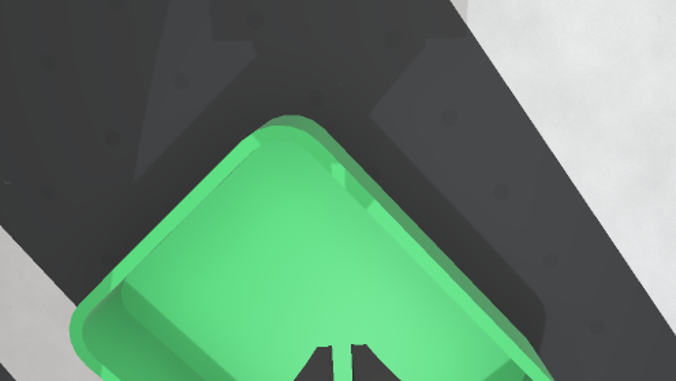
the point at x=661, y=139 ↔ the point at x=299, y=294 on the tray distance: 198 mm
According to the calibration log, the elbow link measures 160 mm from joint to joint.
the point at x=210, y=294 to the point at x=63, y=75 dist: 133 mm
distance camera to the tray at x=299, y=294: 279 mm
